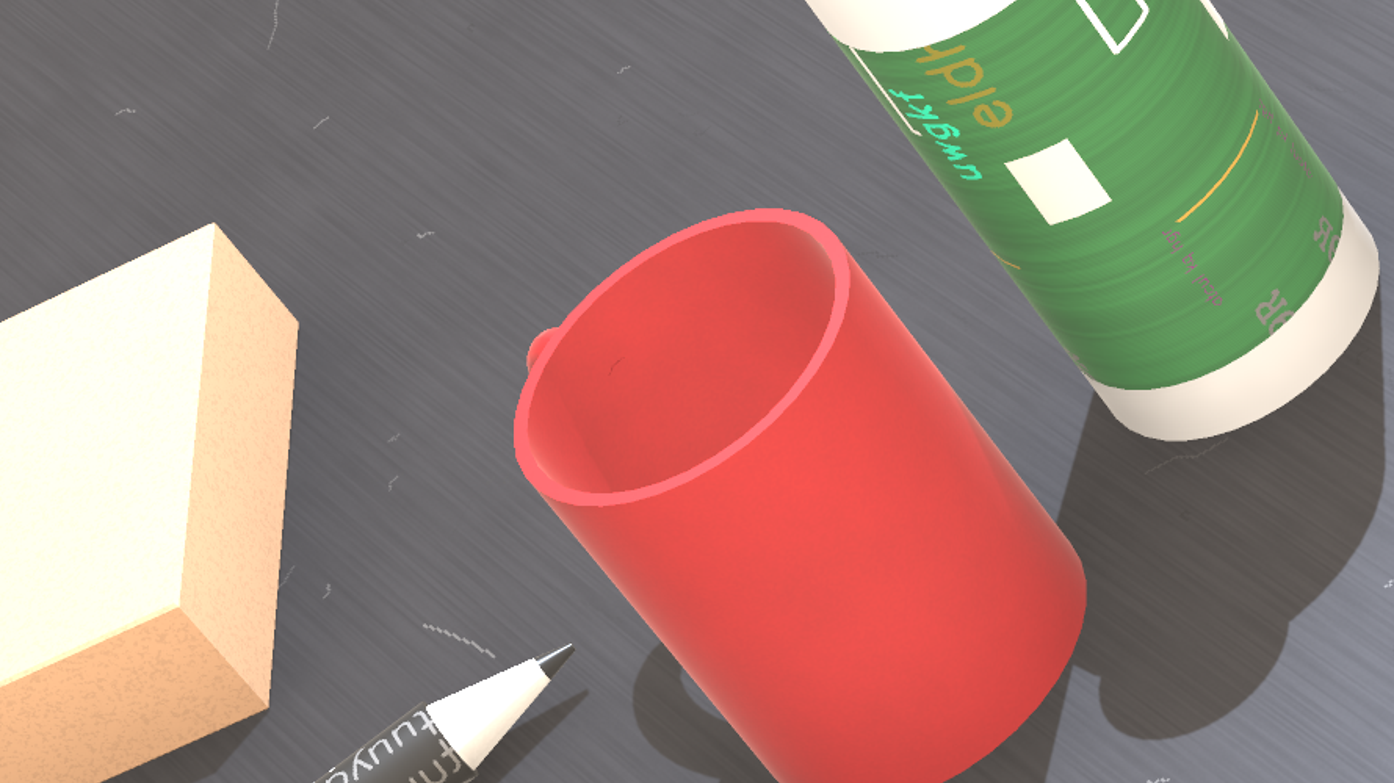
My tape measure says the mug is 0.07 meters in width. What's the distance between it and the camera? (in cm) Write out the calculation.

True size ≈ 7.0 cm (as stated)
Opposite edges: (655, 633), (952, 388)
Size in the image = √((952 - 655)² + (633 - 388)²) = 385 px
Focal length ≈ 6910 px
Distance from the camera = focal length · true size / size in the image = 6910 · 7.0 / 385 = 125.6 cm
